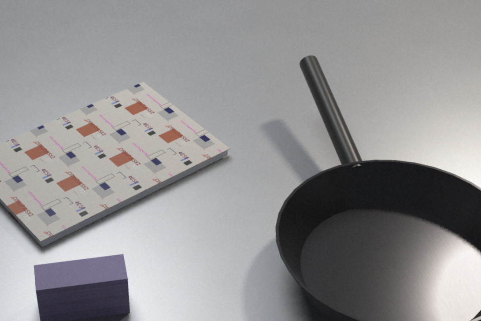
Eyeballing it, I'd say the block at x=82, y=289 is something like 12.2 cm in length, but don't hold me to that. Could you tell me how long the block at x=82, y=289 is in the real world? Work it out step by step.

Distance: about 92.4 cm
Endpoints: (36, 295), (128, 283)
Size in the image = sqrt((128 - 36)^2 + (295 - 283)^2) = 93 px
Focal length: about 990 px
Real size = distance * size in the image / focal length = 92.4 * 93 / 990 = 8.7 cm
